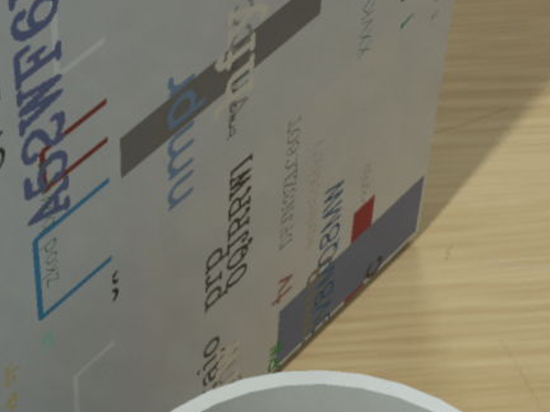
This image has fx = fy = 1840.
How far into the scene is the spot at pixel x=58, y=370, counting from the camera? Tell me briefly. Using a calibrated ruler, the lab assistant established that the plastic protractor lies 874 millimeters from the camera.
343 millimeters.
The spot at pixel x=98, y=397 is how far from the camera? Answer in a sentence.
It's about 363 millimeters away.
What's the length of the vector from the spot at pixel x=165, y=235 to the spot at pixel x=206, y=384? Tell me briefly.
roughly 64 millimeters
